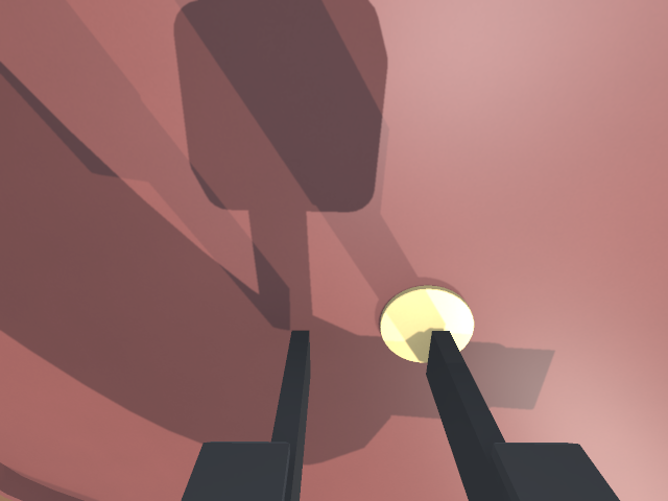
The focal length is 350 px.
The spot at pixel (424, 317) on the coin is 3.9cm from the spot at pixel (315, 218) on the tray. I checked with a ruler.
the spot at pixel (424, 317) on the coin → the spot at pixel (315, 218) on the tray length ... 3.9cm
